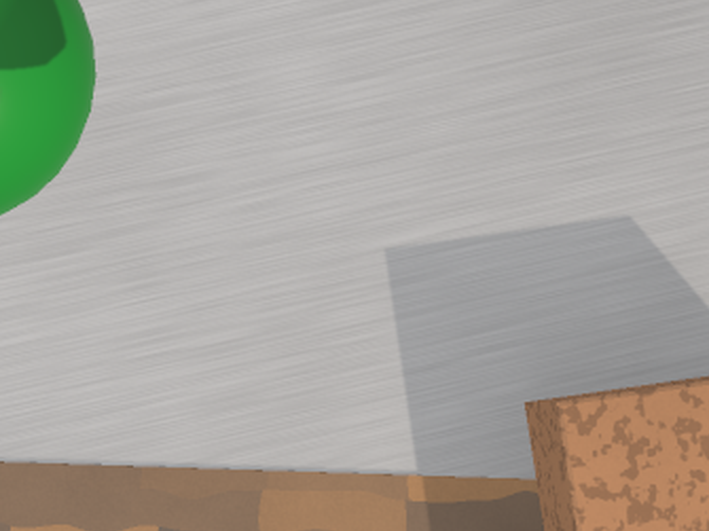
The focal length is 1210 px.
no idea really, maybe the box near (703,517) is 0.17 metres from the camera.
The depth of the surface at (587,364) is 0.281 metres.
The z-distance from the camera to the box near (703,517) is 0.243 metres.
